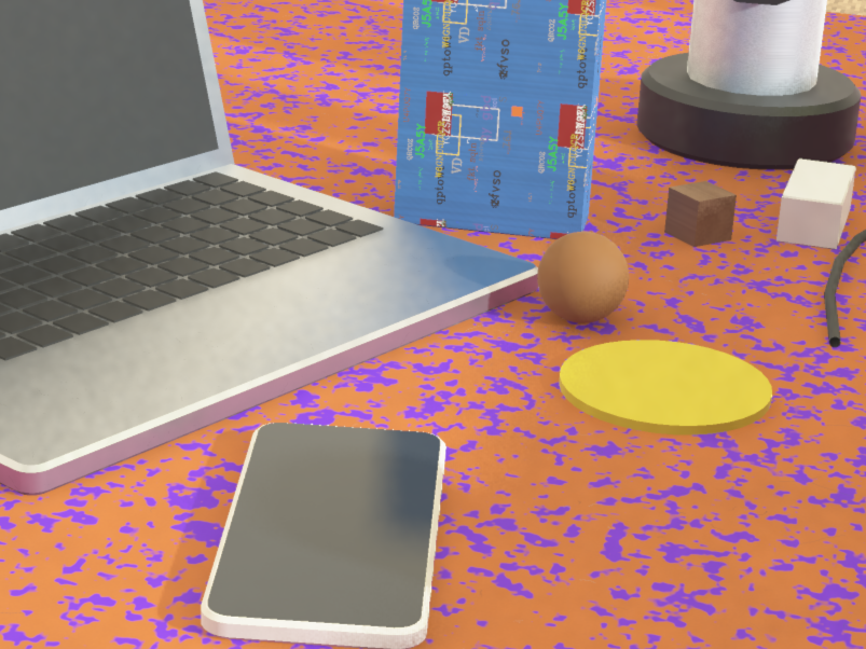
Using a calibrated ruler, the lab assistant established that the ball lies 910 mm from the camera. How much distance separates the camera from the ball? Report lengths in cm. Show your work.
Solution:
Distance from the camera = 91.0 cm (your figure)
So the depth is 91.0 cm.
